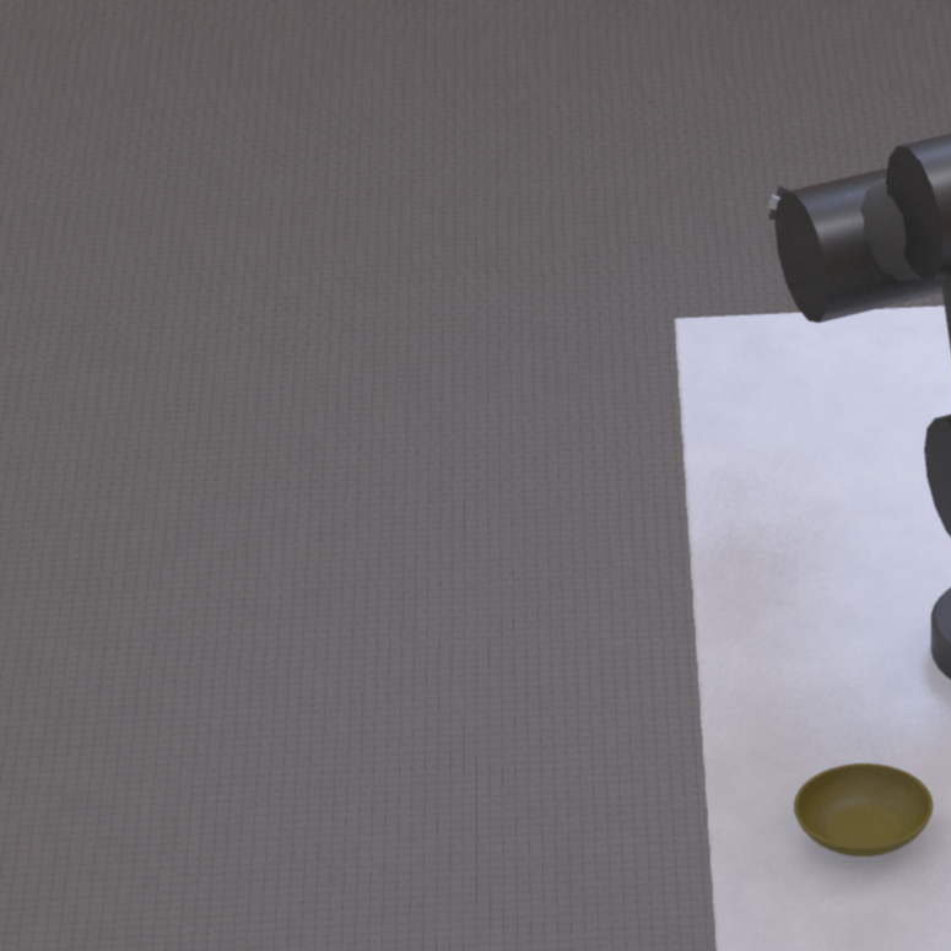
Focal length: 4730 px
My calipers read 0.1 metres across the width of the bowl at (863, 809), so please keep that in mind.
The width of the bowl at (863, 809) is 0.1 metres.
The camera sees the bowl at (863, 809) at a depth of 3.46 metres.
